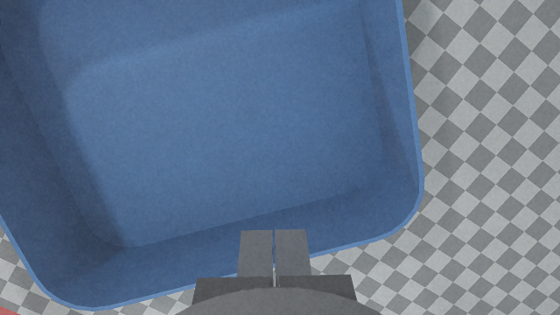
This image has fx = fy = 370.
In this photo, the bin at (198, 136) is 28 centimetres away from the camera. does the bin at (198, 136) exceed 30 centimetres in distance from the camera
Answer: no
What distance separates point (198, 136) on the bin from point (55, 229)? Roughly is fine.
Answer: A string stretched from point (198, 136) on the bin to point (55, 229) would measure 12 centimetres.
